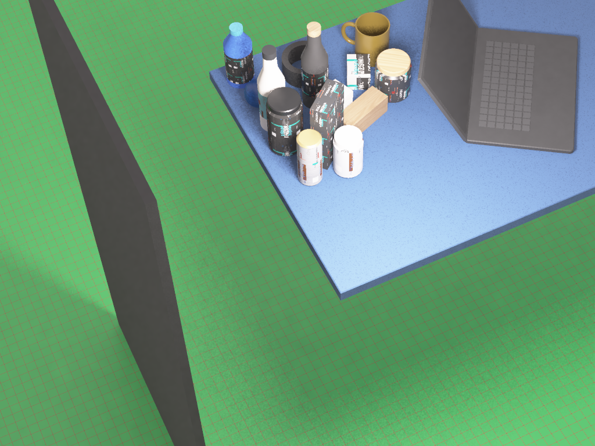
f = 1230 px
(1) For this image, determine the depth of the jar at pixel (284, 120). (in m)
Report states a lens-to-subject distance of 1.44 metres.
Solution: 1.44 metres
